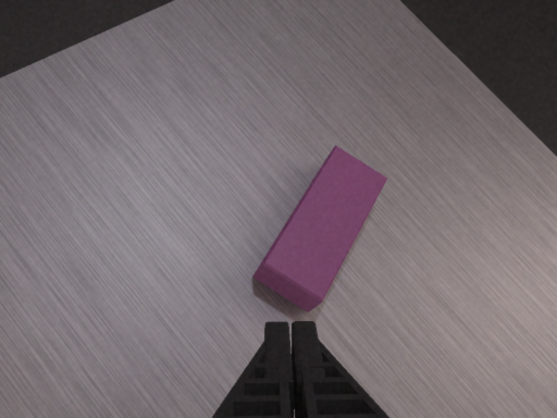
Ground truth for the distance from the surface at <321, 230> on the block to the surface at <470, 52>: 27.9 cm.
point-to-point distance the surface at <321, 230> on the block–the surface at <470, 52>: 27.9 cm
